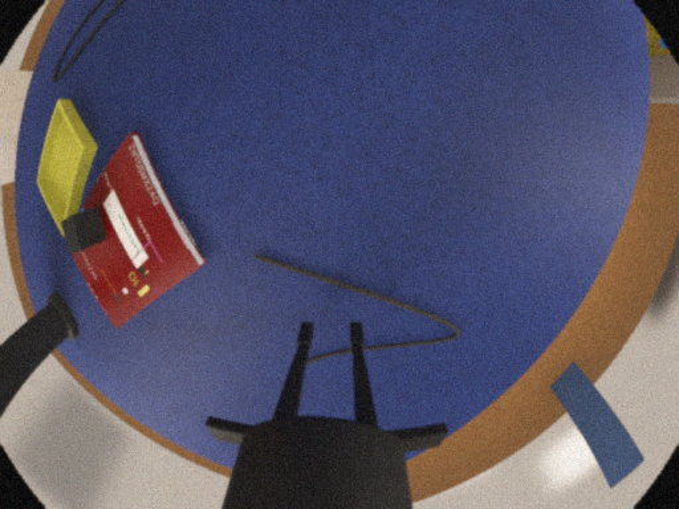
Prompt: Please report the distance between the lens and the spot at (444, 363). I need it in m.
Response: 0.206

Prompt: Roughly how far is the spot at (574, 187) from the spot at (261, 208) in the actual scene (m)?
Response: 0.271

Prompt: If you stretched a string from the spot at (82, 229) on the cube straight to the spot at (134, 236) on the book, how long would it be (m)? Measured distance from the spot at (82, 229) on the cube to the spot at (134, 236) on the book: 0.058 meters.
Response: 0.058

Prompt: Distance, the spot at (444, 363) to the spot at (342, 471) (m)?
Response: 0.195

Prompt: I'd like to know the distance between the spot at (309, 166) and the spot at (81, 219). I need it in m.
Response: 0.208

